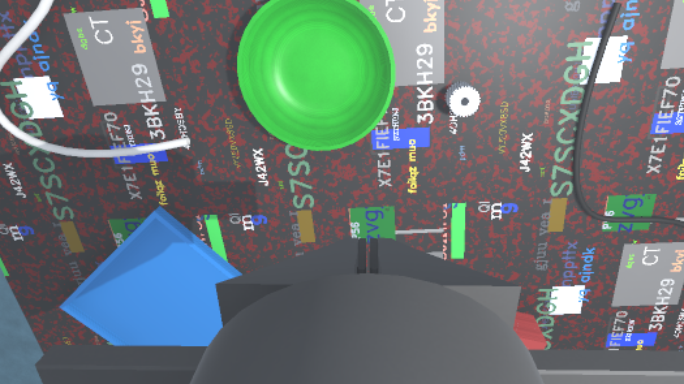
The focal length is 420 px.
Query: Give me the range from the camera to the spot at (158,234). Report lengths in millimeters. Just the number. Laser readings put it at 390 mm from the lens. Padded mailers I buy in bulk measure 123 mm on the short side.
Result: 390
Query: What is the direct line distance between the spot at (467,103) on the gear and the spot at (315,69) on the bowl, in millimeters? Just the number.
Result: 115
